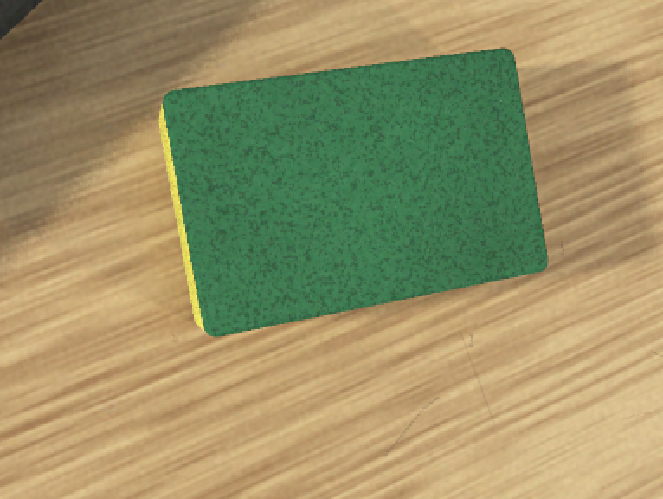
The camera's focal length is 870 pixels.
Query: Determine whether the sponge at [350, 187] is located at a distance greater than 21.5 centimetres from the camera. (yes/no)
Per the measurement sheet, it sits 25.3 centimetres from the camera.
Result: Yes
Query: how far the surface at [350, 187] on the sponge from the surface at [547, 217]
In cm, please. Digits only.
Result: 9
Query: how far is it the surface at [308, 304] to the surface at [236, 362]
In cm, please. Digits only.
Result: 4.5
